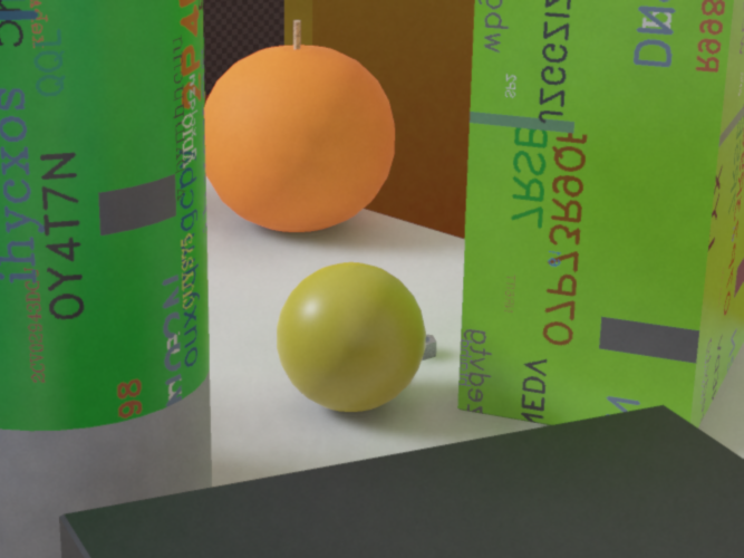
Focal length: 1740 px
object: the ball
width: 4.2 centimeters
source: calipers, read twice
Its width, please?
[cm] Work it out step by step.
Physical size ≈ 4.2 cm (given)
So the width is 4.2 cm.
